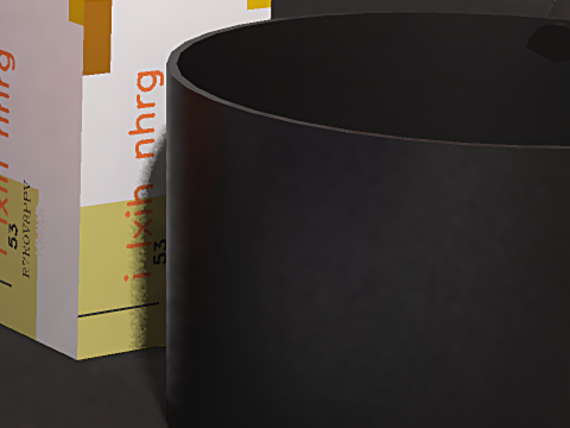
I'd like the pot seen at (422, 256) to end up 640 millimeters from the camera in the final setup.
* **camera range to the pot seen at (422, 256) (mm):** 890
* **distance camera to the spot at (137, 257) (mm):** 1060
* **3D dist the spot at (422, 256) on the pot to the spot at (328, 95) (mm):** 181
